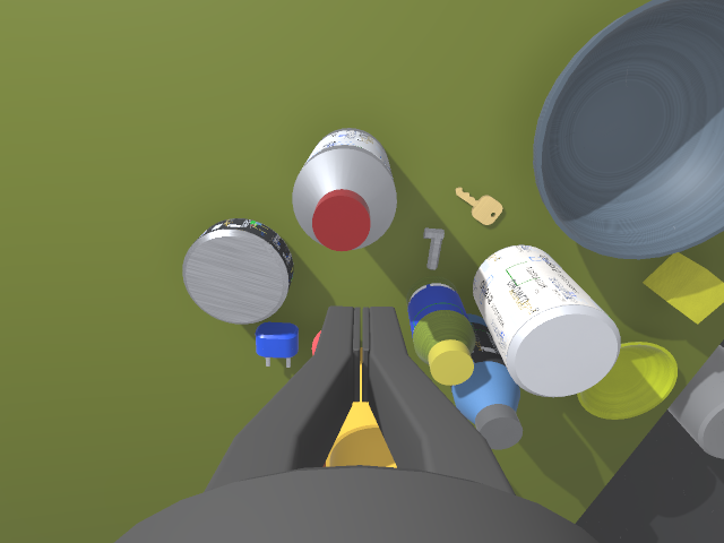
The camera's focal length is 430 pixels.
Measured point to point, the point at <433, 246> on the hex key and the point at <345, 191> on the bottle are 15.5 centimeters apart.
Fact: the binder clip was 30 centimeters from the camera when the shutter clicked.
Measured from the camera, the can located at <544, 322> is 27.4 centimeters away.
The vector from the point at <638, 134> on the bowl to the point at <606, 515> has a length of 72.6 centimeters.
